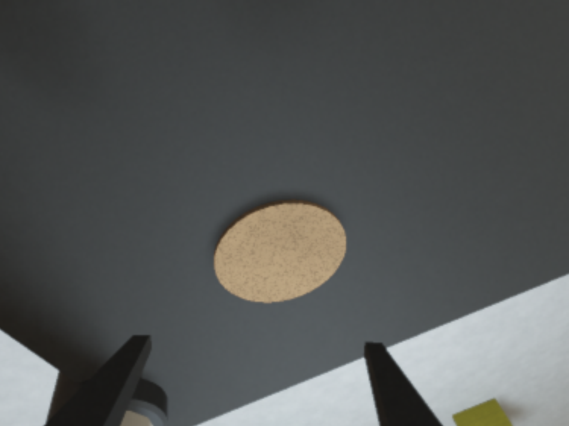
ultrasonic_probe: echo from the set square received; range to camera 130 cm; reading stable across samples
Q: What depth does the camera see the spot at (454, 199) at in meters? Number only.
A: 0.277
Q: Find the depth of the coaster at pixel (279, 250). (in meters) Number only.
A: 0.266
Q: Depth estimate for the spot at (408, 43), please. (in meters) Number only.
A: 0.198
